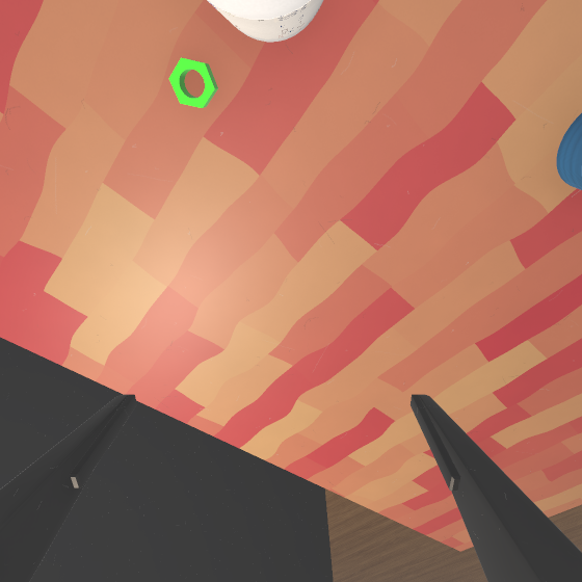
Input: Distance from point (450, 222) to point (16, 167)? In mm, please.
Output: About 263 mm.
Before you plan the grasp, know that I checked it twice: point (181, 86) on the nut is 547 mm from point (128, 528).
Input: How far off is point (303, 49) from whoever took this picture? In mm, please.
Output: That's 165 mm.
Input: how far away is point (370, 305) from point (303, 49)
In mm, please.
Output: I get 162 mm.
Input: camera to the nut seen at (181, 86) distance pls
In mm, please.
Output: The camera is 167 mm from the nut seen at (181, 86).
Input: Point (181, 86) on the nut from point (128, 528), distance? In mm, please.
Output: That's given as 547 mm.
